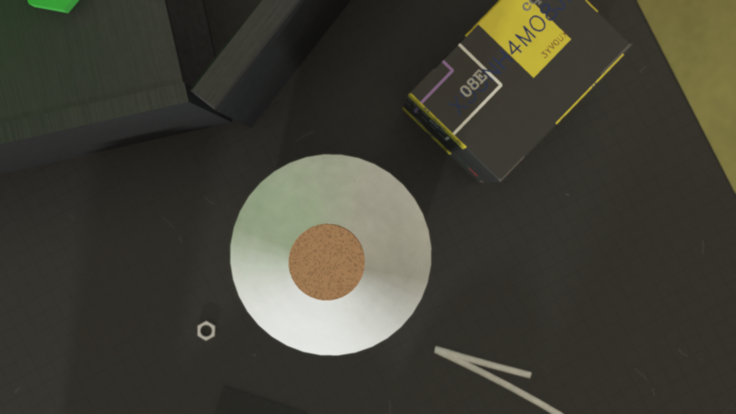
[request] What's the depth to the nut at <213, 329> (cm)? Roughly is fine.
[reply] About 100 cm.
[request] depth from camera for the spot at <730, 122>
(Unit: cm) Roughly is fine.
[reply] About 188 cm.
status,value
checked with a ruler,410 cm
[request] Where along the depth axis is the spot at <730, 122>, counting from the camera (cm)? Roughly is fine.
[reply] 410 cm.
